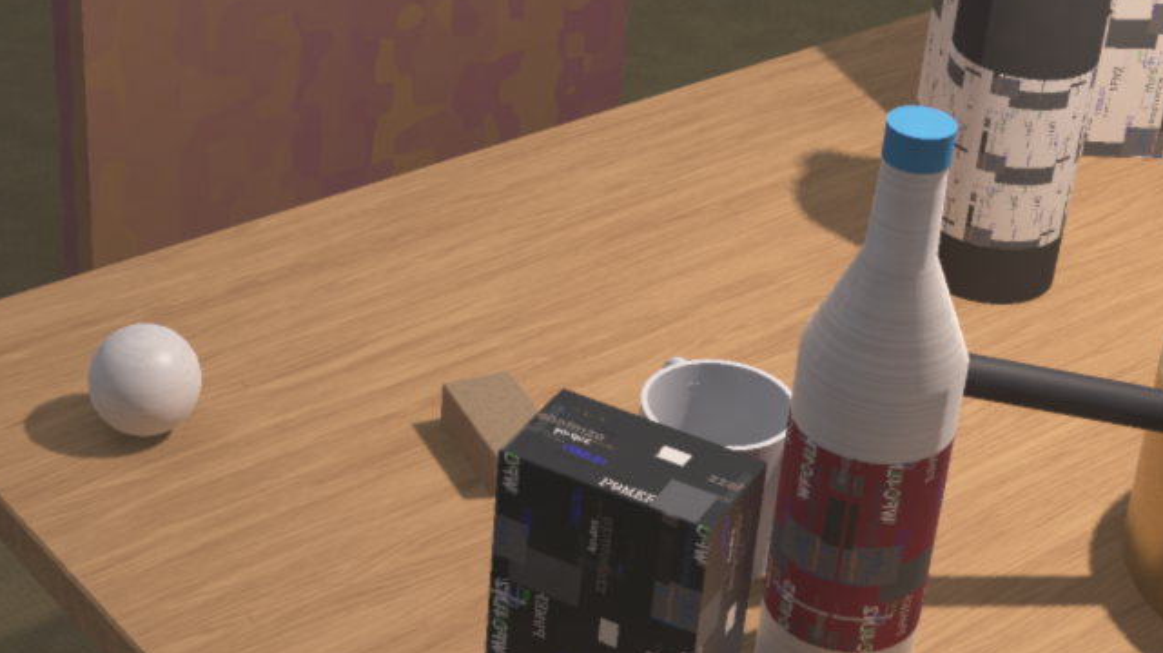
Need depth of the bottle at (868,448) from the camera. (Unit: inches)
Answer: Roughly 40.9 inches.
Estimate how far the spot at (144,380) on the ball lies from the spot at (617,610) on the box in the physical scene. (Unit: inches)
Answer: Roughly 14.1 inches.
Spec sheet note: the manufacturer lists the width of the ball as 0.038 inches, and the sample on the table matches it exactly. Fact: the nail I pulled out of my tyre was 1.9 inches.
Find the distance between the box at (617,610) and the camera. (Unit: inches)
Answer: Roughly 39.1 inches.
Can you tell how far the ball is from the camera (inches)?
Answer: Roughly 48.9 inches.
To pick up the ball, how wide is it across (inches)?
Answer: It looks closer to 2.3 inches, so I'd double-check that 0.038 inches.
